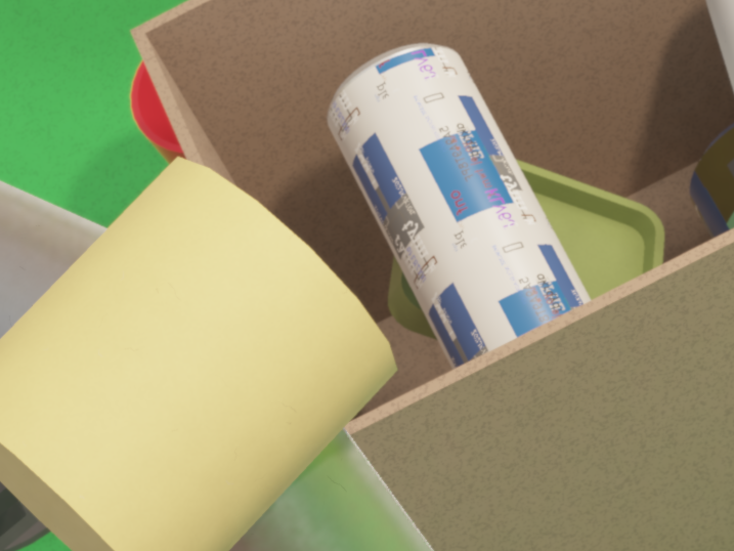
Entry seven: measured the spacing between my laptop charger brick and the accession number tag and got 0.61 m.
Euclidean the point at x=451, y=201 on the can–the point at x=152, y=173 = 0.32 m
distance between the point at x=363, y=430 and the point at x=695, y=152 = 0.33 m
